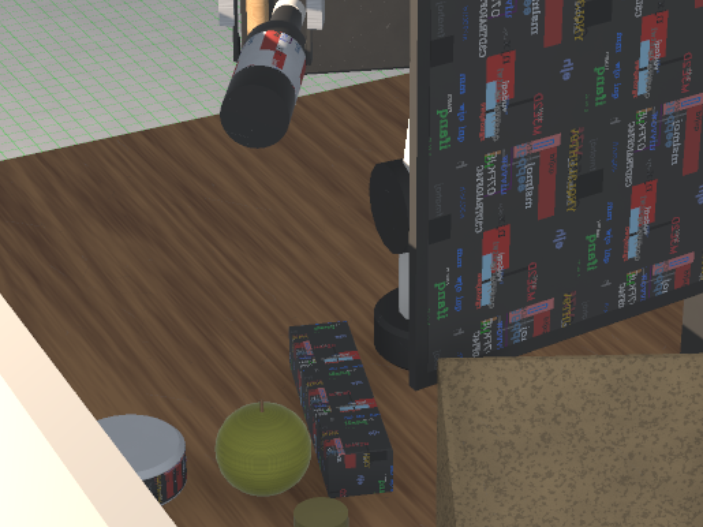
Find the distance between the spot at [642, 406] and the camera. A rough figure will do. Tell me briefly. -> 1.4 m, roughly.
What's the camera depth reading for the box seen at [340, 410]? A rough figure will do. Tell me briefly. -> 1.6 m from the camera.
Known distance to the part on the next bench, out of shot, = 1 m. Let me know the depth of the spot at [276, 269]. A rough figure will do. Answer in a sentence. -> It's 1.8 m away.
